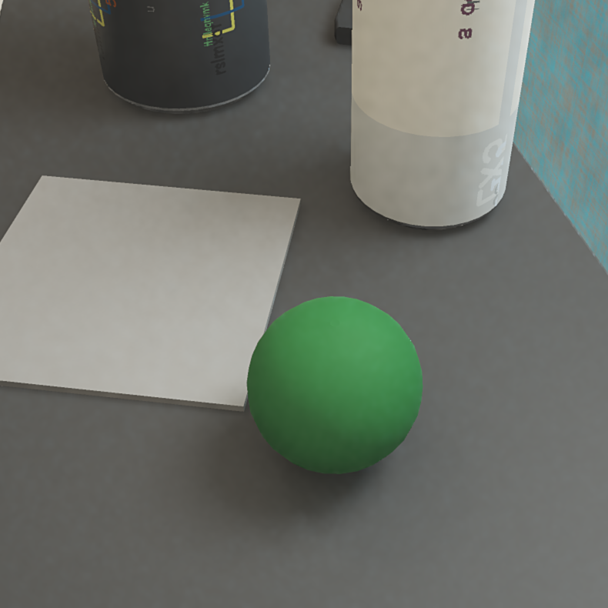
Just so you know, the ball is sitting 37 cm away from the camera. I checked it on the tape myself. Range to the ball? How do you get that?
Depth = 37.0 cm (as stated)
There's nothing to calculate: the depth is 37.0 cm.
